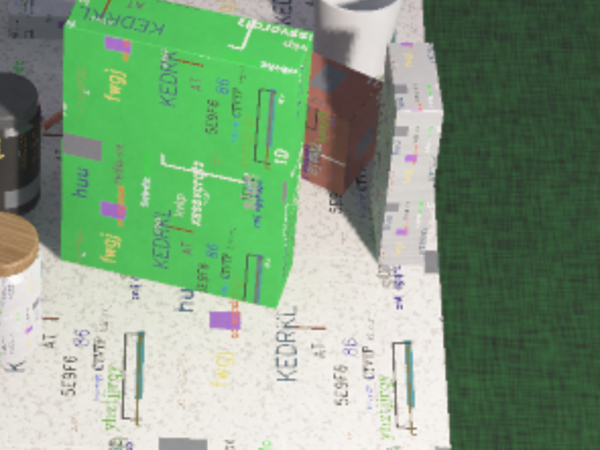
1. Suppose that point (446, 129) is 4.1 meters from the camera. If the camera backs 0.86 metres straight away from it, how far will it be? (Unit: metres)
4.96 metres.
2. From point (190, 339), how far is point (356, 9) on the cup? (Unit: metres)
0.44 metres.
